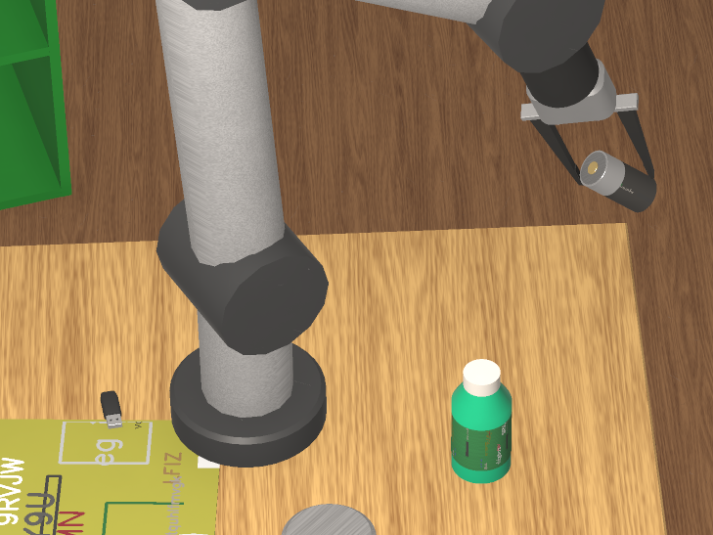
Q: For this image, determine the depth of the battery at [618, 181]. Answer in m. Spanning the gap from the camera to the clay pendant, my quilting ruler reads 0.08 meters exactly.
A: 3.5 metres
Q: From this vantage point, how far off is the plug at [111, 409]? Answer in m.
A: 3.44 metres
